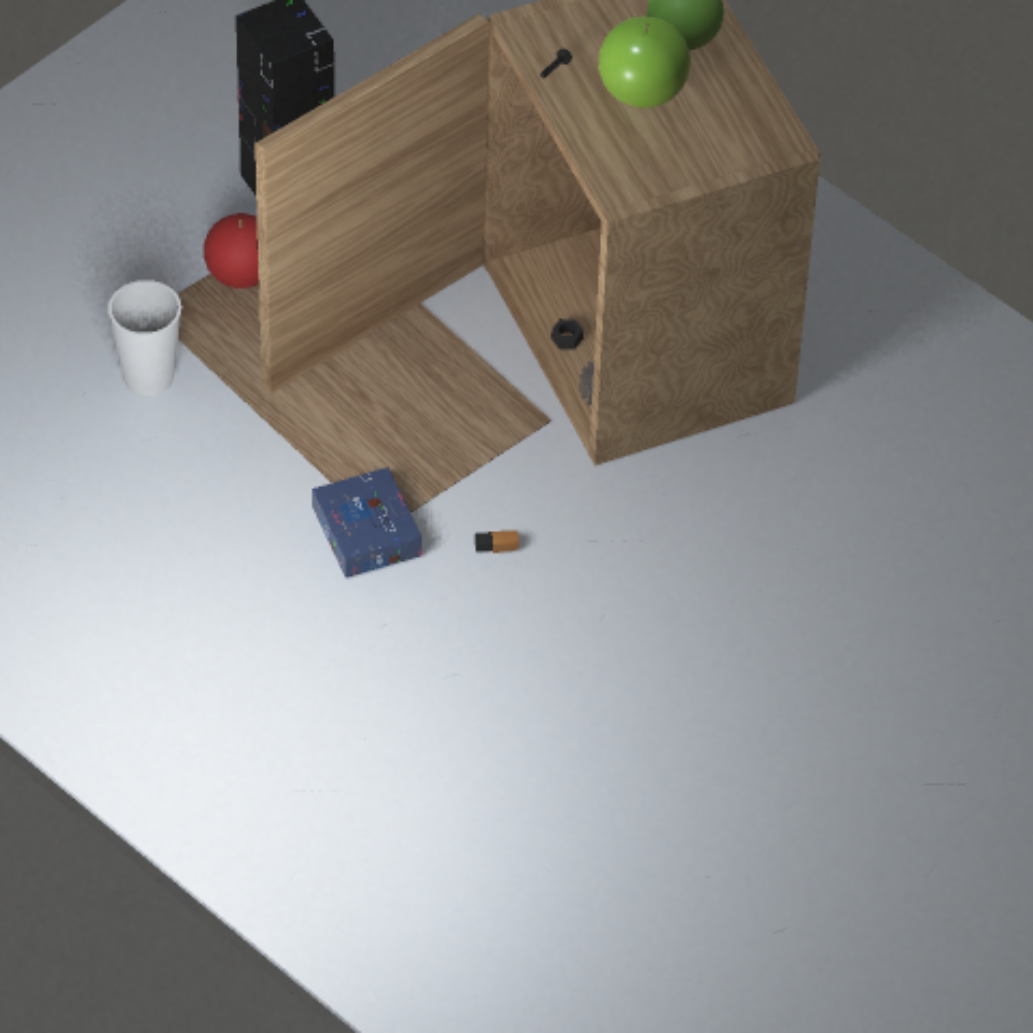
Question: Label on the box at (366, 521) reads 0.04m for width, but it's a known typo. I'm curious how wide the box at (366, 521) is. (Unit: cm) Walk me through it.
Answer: Distance from the camera ≈ 443.9 cm
Edges: (325, 534), (407, 510)
Size in pixels = sqrt((407 - 325)^2 + (534 - 510)^2) = 85 px
Focal length ≈ 4940 px
Actual size = distance from the camera * size in pixels / focal length = 443.9 * 85 / 4940 = 7.6 cm
